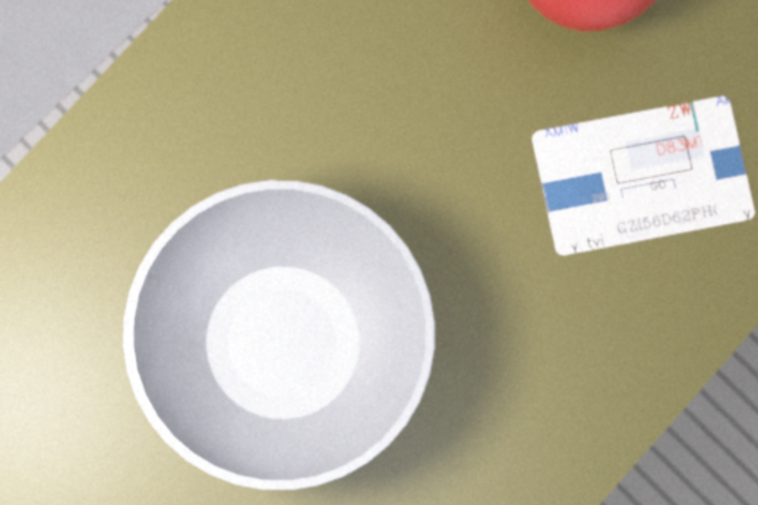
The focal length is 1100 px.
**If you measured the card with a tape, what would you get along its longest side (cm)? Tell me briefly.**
Around 8.6 centimetres long.

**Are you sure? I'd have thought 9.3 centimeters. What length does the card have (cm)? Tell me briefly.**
It measures roughly 8.6 centimetres.

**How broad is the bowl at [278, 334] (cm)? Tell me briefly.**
Maybe 11.7 centimetres.

